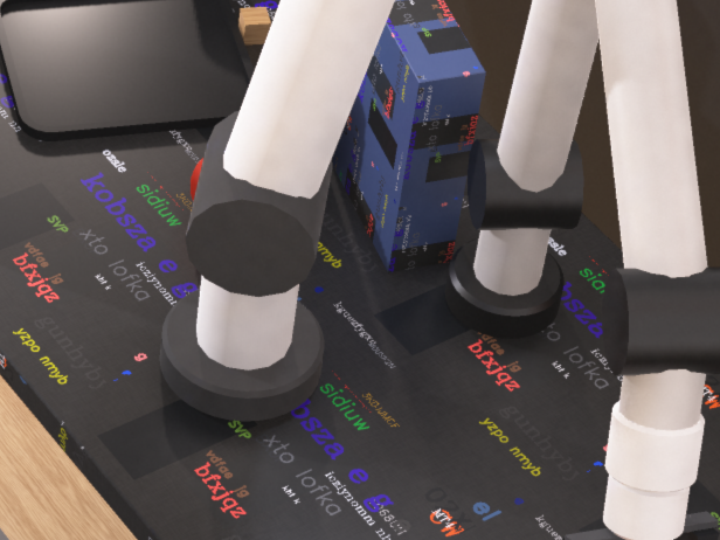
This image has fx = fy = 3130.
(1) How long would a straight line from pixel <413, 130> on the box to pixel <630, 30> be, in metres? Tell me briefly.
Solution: They're about 0.4 metres apart.
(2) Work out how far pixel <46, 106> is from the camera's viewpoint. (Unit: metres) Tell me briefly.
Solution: That's 2.79 metres.
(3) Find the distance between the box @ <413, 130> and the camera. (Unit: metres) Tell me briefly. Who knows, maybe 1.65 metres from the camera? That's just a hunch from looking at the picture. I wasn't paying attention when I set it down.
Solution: I'd estimate 2.57 metres.
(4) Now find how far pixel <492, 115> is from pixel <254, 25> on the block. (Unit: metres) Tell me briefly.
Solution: They're about 0.62 metres apart.
